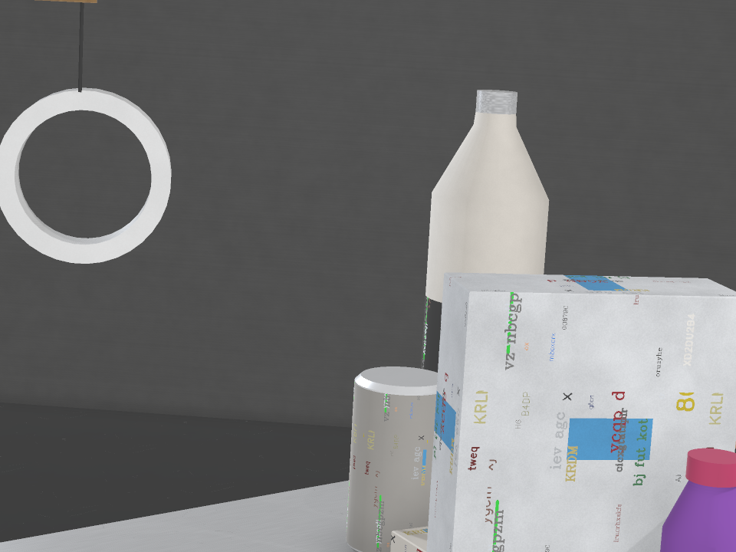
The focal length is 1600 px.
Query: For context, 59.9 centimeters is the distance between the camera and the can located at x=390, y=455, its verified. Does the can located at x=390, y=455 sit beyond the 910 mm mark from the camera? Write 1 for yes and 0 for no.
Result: 0
